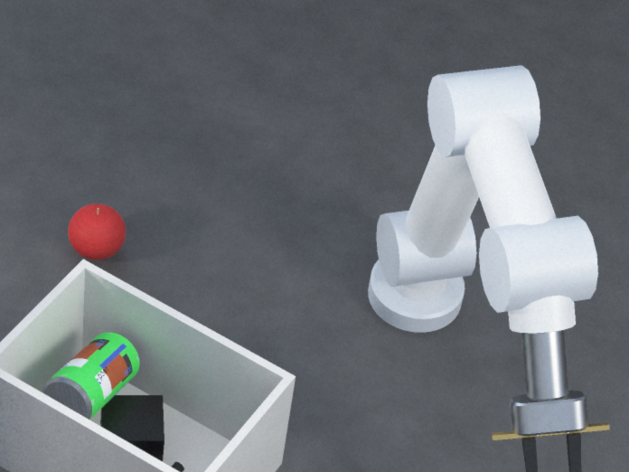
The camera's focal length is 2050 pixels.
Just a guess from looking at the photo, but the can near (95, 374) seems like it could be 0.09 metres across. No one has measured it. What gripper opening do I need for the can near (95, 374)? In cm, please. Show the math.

Distance ≈ 239.8 cm
Opposite edges: (75, 355), (113, 395)
Span in the image = √((113 − 75)² + (395 − 355)²) = 55 px
Real span = distance × span in the image ÷ focal length = 239.8 × 55 ÷ 2050 = 6.4 cm
